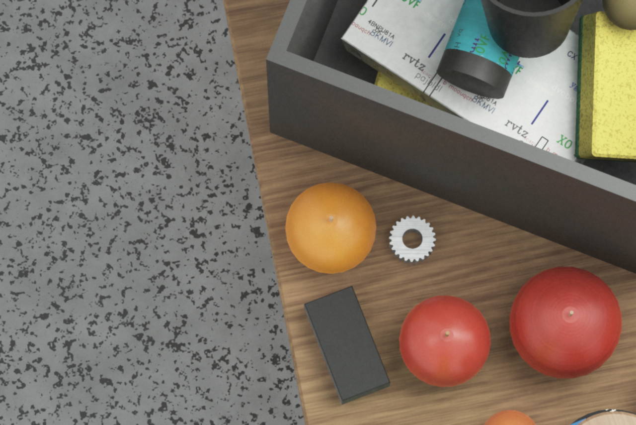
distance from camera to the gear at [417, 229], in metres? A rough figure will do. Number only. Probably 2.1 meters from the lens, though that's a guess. 2
